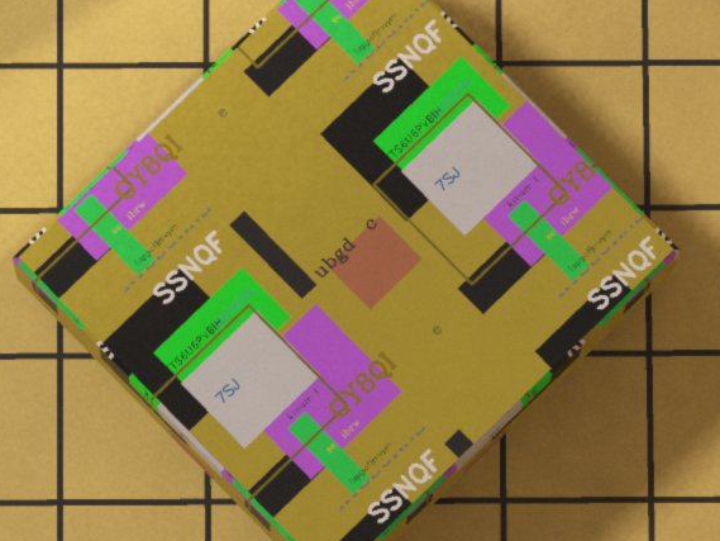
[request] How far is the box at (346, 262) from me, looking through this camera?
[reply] 1.26 meters.
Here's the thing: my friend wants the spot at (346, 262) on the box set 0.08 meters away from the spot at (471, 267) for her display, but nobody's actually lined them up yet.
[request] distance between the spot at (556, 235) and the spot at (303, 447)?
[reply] 0.06 meters.
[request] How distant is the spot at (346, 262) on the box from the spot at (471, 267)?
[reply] 0.02 meters.
